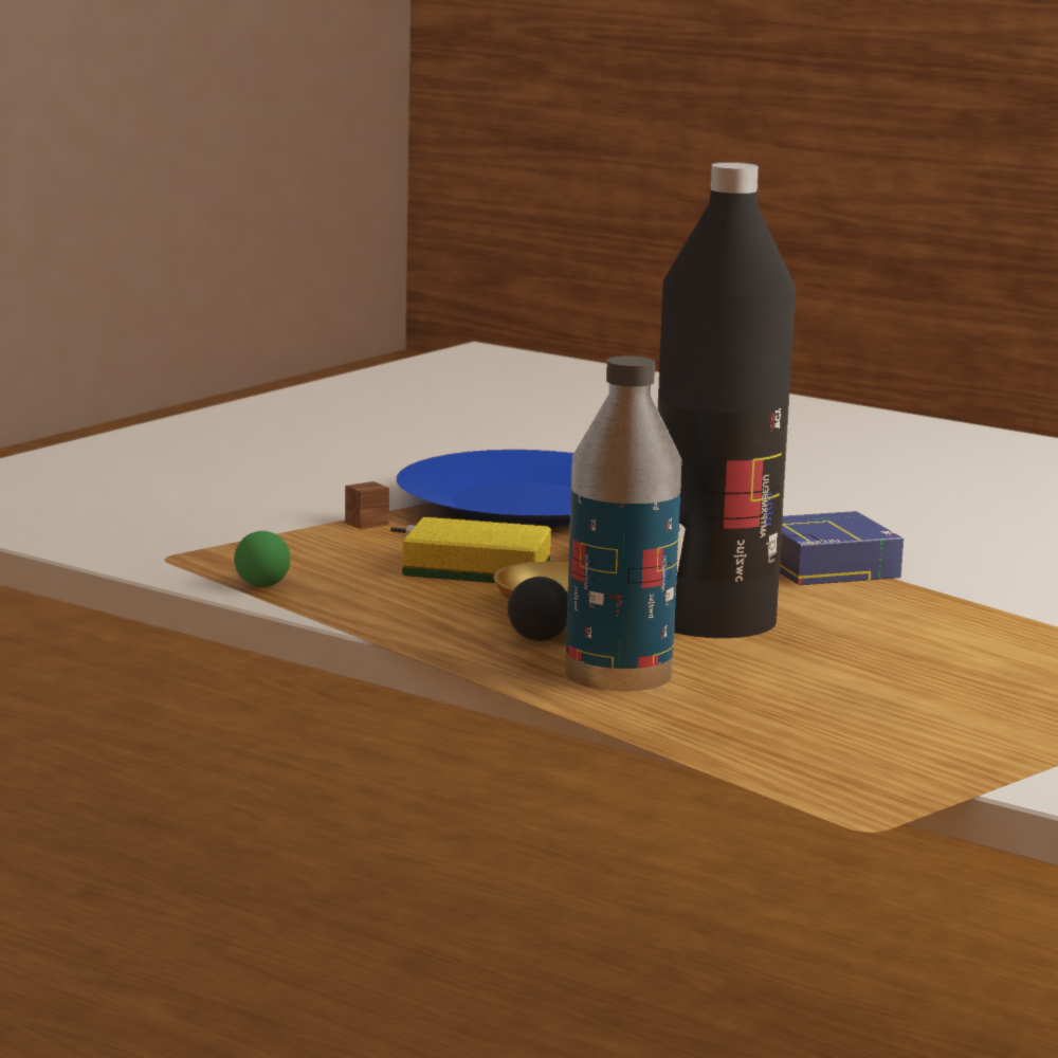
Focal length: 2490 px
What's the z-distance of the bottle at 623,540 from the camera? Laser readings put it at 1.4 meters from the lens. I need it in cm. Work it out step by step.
Distance from the camera = 140.0 cm, as given
No estimate is needed, so the answer is 140.0 cm.
